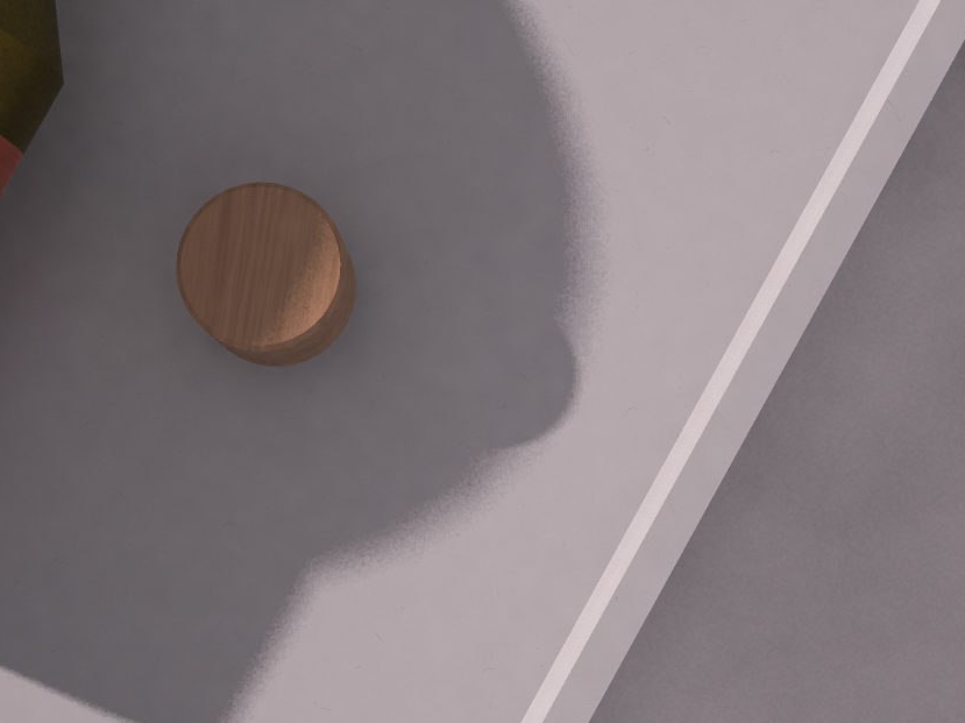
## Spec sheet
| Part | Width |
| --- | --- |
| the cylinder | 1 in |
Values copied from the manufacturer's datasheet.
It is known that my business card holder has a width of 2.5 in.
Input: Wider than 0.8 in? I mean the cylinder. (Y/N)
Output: Y
